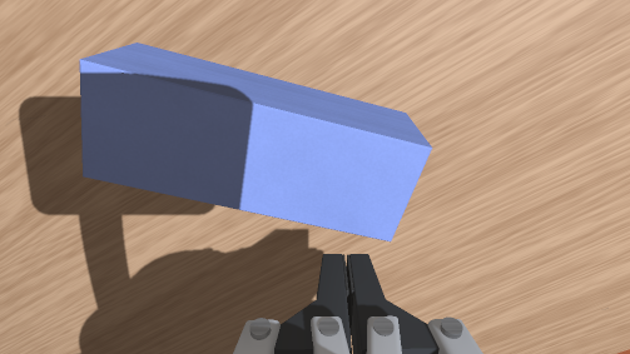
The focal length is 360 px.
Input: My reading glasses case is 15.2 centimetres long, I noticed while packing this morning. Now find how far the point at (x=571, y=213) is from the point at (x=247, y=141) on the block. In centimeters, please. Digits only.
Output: 13.5
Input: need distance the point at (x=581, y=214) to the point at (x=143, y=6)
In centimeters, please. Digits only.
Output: 17.9
